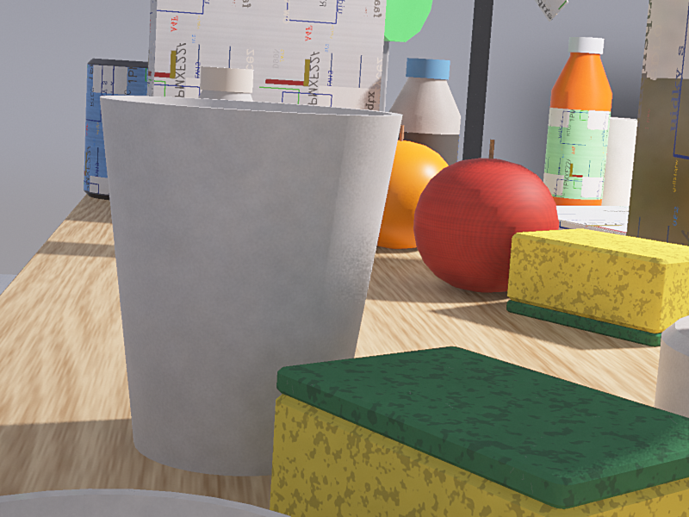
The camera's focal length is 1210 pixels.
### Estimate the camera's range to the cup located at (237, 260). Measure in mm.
313

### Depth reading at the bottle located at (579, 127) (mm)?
1046

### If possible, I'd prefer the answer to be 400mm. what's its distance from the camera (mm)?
1046

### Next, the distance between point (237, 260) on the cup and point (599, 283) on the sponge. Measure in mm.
277

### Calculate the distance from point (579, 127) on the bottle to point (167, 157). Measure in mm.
782

